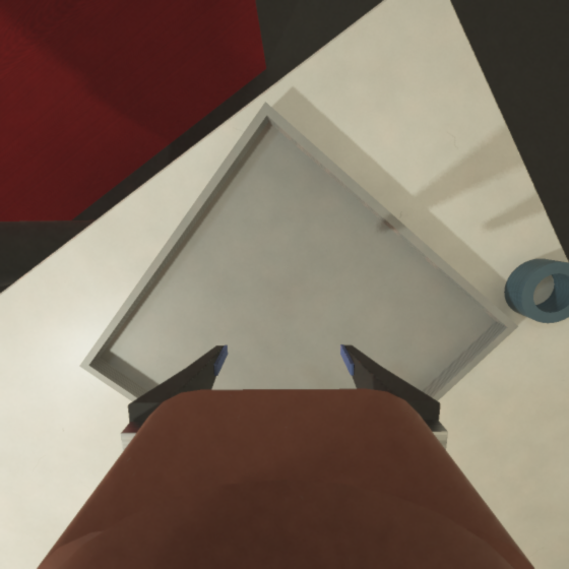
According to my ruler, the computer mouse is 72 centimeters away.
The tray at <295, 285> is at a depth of 24.5 centimeters.
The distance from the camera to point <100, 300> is 25.5 centimeters.
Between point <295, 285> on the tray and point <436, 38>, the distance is 20.6 centimeters.
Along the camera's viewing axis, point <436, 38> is 20.5 centimeters out.
